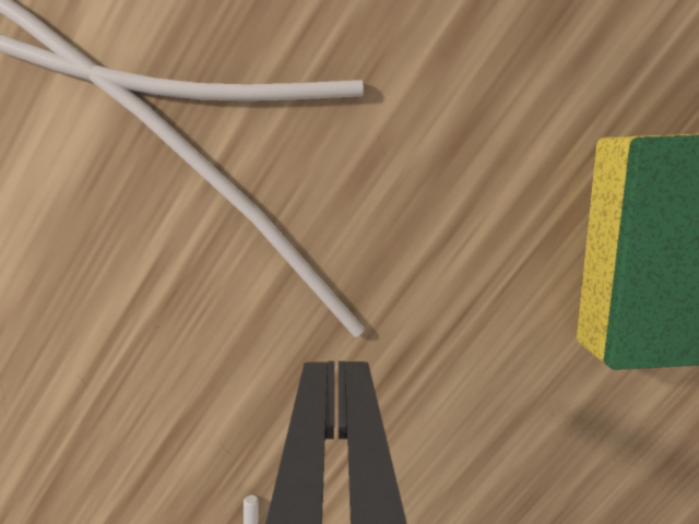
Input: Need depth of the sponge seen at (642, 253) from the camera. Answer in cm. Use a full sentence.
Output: The depth of the sponge seen at (642, 253) is 17.6 centimetres.
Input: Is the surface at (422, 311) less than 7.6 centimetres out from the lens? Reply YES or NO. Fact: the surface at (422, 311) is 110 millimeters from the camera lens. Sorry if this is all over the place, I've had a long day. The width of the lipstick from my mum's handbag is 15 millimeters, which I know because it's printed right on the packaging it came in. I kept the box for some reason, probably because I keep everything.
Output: NO
